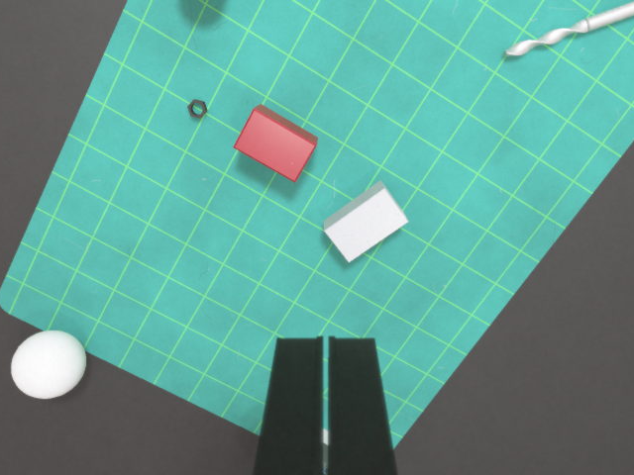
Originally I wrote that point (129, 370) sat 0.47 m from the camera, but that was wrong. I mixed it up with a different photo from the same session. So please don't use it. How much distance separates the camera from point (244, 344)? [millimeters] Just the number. 360
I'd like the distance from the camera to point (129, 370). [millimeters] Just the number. 368
